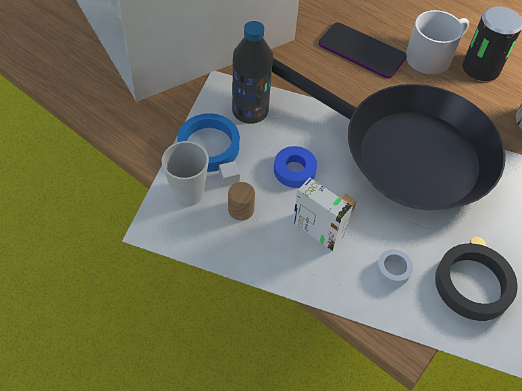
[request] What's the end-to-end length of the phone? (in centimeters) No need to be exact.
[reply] It's about 15cm long.
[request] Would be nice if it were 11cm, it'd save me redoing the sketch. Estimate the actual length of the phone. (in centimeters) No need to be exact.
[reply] I'd put the phone at 15cm.
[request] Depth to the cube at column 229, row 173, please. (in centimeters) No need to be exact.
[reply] Close to 99cm.
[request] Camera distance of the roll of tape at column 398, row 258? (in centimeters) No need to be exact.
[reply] Roughly 92cm from the viewpoint.
